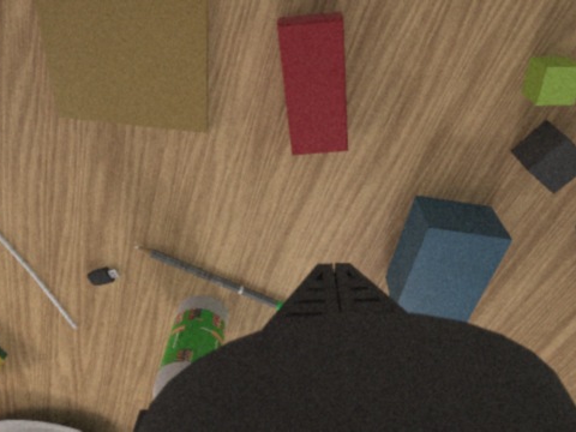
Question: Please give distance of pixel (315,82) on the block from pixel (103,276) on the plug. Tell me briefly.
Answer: I'd say 23.3 centimeters.

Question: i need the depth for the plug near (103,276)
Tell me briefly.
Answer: Looks like 36.2 centimeters.

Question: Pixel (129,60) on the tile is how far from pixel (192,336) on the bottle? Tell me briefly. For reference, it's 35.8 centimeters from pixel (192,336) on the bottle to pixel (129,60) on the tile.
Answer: I get 35.8 centimeters.

